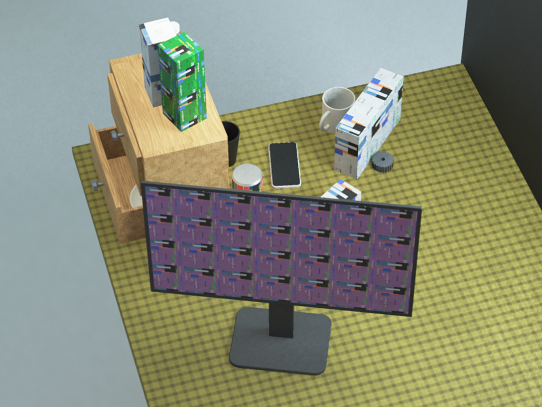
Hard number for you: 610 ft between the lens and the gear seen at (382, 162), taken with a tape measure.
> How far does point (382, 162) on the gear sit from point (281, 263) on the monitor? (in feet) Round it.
2 ft
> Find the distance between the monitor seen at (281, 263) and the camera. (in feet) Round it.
12 ft
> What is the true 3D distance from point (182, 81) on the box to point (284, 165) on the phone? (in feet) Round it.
2 ft
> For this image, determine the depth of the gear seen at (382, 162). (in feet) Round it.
It looks closer to 14 ft, so I'd double-check that 610 ft.
